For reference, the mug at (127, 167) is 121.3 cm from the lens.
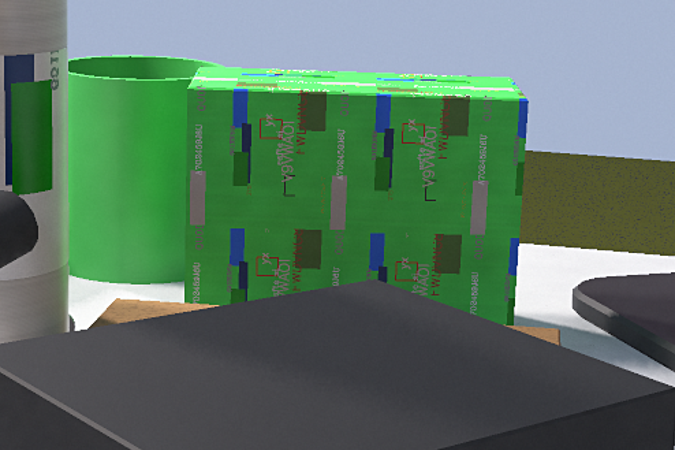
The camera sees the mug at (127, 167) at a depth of 121.3 cm.
